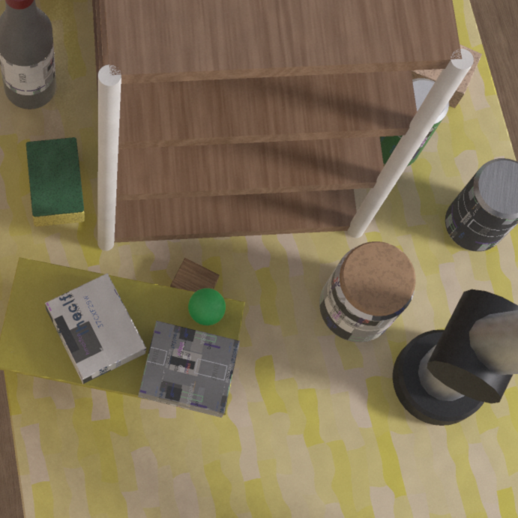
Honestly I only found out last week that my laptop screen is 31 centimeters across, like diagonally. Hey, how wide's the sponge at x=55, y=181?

Around 6 centimeters across.

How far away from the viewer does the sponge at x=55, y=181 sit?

138 centimeters.

